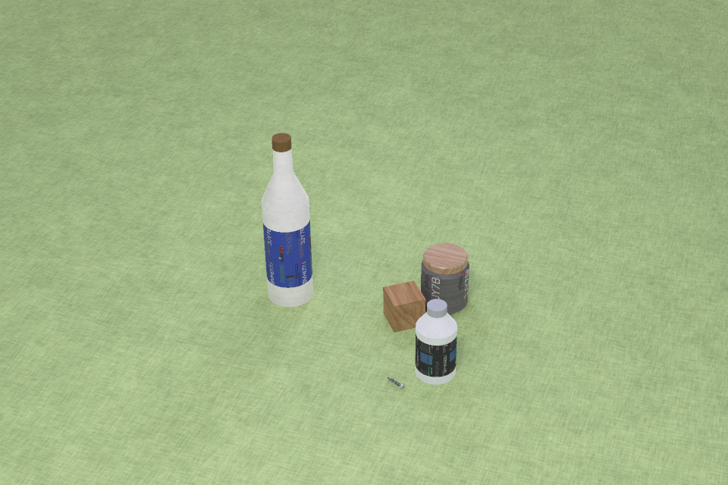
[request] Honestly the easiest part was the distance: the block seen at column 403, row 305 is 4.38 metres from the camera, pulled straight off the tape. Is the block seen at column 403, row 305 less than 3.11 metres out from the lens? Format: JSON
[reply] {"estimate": false}
